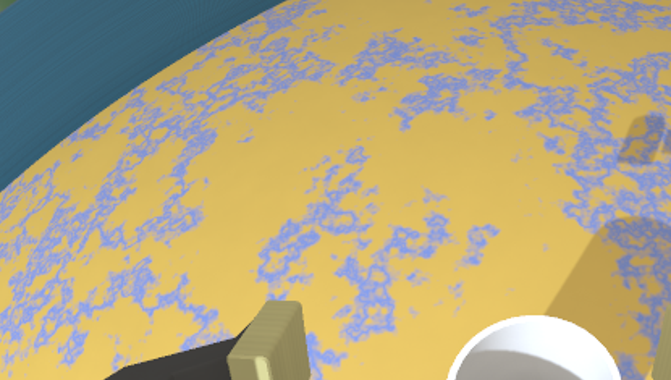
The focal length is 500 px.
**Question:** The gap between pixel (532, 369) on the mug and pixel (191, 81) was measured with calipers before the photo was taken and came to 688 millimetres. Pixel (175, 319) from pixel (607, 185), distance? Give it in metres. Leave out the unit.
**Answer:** 0.429

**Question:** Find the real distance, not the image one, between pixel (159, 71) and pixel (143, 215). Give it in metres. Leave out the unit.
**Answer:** 0.381

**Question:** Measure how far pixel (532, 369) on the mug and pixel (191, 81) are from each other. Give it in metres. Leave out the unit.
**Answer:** 0.688

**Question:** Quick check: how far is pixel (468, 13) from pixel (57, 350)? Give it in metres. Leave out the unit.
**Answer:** 0.702

